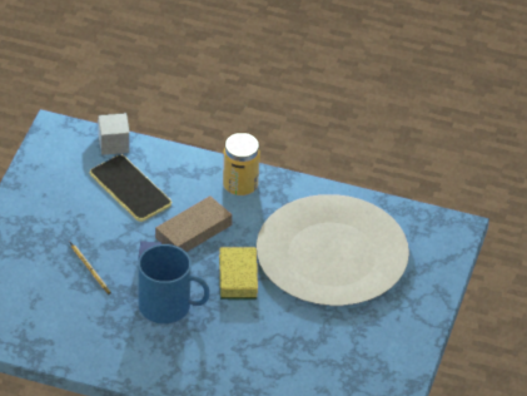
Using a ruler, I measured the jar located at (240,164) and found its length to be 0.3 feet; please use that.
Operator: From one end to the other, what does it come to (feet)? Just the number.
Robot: 0.3
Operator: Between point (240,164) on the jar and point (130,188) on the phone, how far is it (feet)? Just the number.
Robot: 0.6
